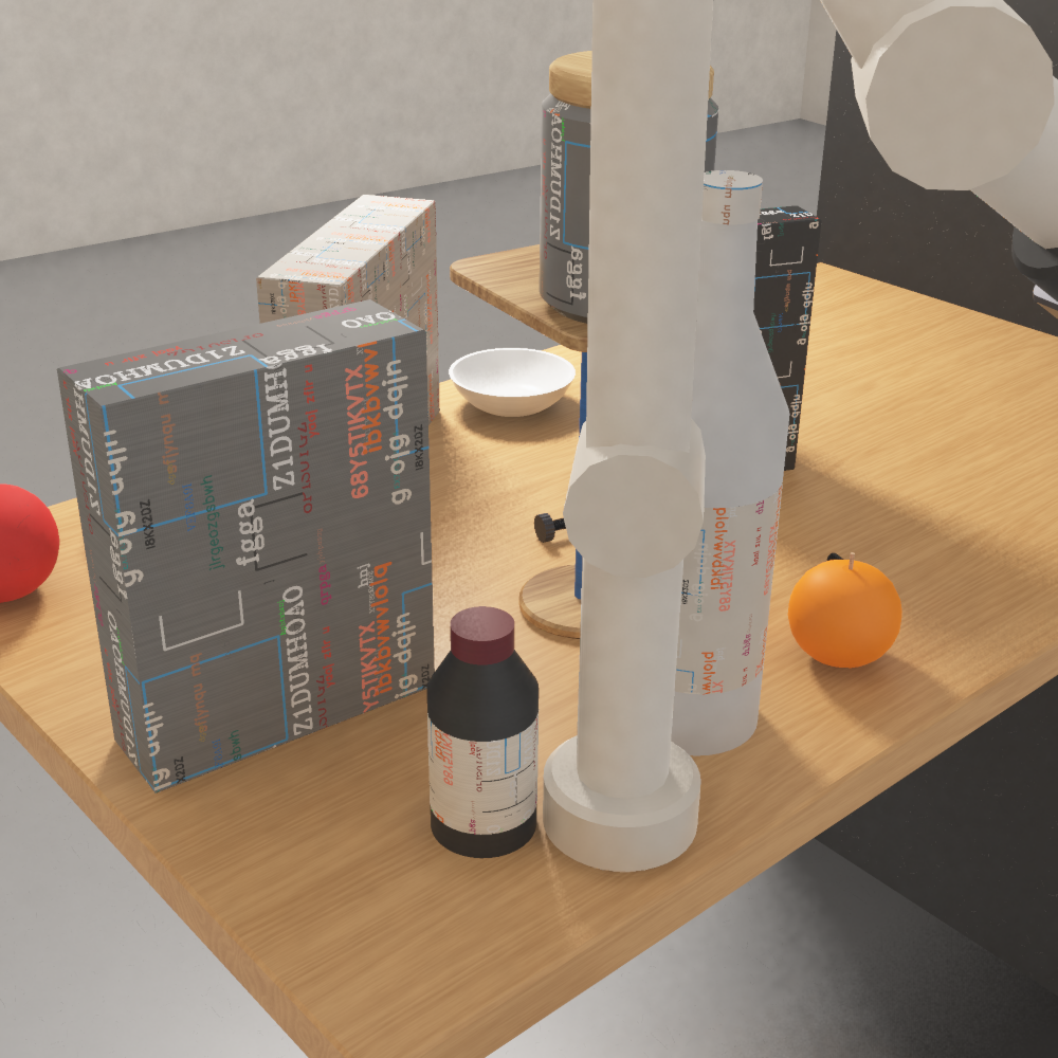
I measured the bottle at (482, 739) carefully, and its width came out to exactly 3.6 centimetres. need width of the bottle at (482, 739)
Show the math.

Actual size = 3.6 cm (your figure)
No estimate is needed, so the answer is 3.6 cm.
